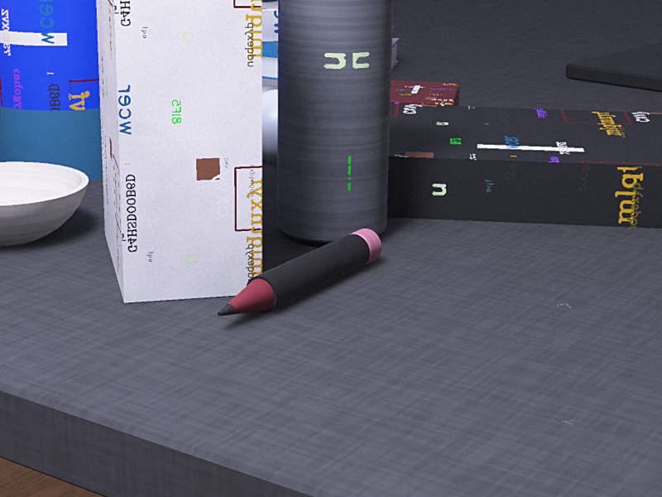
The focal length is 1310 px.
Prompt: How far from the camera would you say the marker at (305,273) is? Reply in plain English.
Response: The marker at (305,273) sits about 543 mm away.

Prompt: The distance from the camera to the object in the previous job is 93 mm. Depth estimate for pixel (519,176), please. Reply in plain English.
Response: Roughly 655 mm.

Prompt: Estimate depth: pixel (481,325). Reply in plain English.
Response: Pixel (481,325) sits about 522 mm away.

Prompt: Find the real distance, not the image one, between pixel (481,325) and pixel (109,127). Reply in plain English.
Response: Looks like 179 mm.

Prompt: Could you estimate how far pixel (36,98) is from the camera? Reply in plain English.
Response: Approximately 710 mm.

